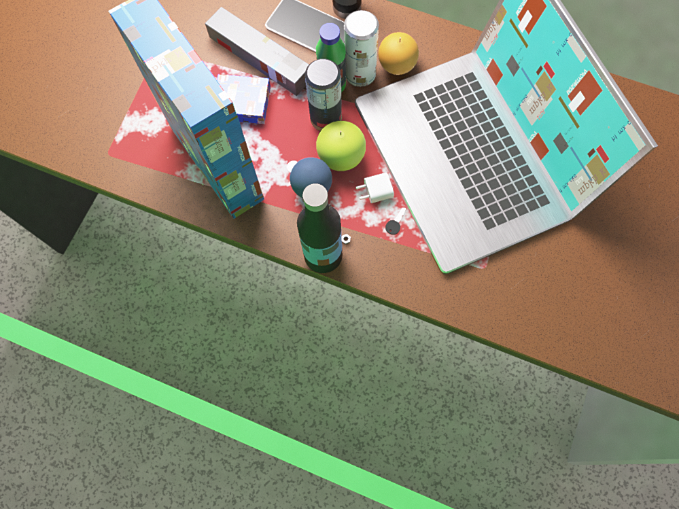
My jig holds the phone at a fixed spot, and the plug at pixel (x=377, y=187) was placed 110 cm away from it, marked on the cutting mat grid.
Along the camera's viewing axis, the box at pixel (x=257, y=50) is 117 cm out.
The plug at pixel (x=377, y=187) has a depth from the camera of 110 cm.
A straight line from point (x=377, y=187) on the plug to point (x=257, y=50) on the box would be 34 cm long.
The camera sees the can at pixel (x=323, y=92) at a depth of 104 cm.
